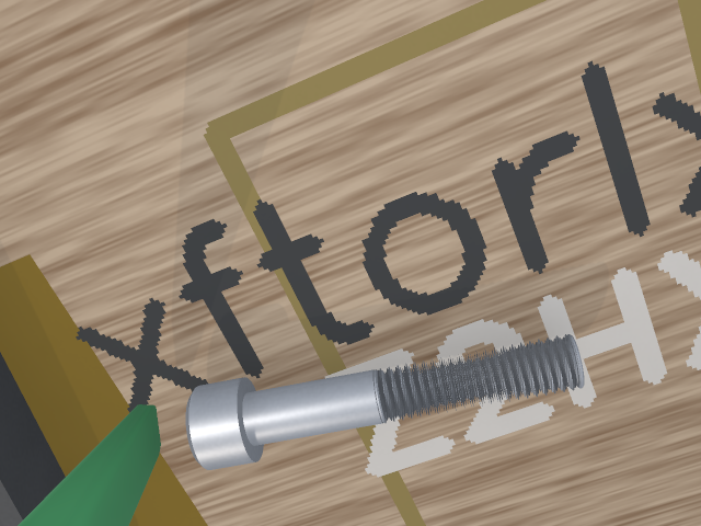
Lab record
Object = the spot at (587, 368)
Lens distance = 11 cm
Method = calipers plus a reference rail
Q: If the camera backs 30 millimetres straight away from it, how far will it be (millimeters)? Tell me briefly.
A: That comes to 140 millimetres.
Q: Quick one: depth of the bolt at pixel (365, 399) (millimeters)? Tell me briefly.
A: Depth: 102 millimetres.
